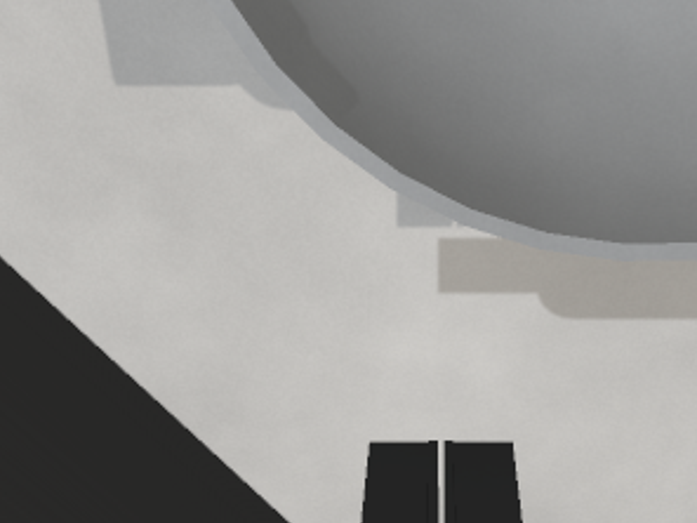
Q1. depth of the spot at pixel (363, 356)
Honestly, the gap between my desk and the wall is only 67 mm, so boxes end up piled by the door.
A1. The depth is 197 mm.

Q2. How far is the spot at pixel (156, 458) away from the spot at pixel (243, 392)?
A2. It's about 558 mm.

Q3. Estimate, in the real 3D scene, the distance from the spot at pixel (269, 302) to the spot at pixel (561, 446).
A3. Estimated: 79 mm.

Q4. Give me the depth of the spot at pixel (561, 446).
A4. Its depth is about 204 mm.

